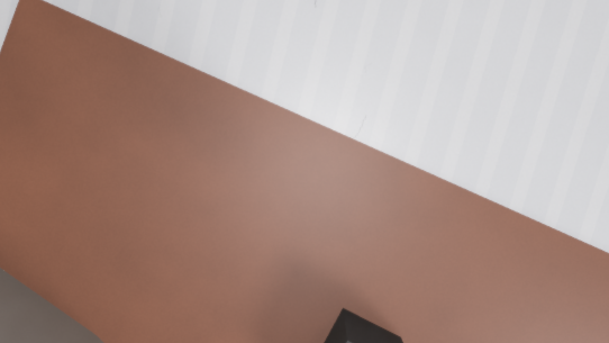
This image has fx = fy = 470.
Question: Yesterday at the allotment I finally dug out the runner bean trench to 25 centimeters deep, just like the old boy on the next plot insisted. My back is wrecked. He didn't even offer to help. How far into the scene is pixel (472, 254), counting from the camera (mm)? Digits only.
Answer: 182

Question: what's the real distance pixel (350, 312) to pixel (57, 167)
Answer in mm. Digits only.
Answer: 125

